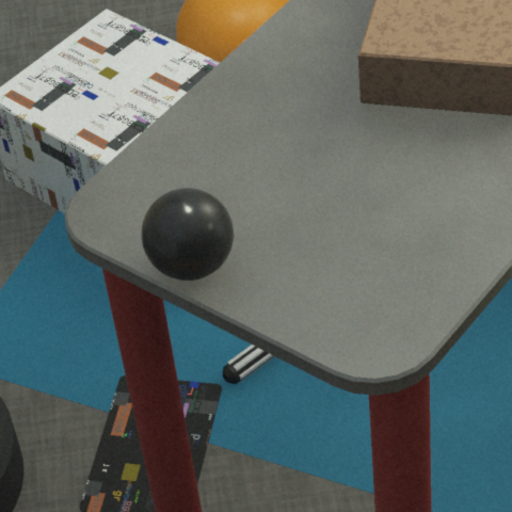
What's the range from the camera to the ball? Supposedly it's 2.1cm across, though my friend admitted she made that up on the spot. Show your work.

Real span ≈ 3.0 cm
Endpoints: (141, 234), (233, 234)
Apparent span = 233 - 141 = 92 px
Focal length ≈ 1620 px
Depth = focal length · real span / apparent span = 1620 · 3.0 / 92 = 52.8 cm
